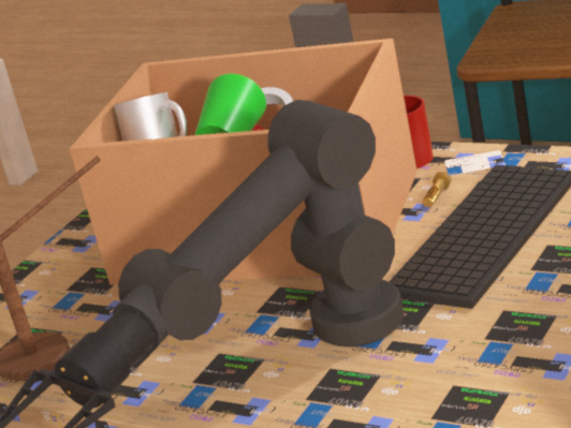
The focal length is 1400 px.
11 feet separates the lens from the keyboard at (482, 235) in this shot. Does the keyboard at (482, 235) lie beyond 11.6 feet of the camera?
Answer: no
